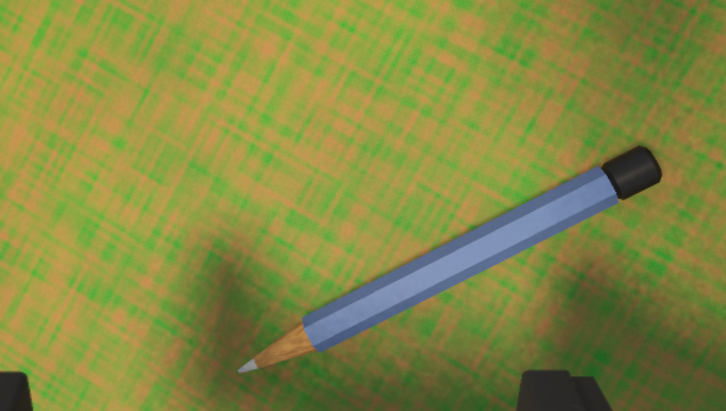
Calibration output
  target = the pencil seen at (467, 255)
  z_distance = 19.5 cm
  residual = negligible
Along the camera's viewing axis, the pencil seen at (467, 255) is 19.5 cm out.
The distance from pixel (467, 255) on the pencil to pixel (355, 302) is 2.5 cm.
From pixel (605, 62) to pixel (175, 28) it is 9.1 cm.
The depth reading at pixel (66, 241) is 21.4 cm.
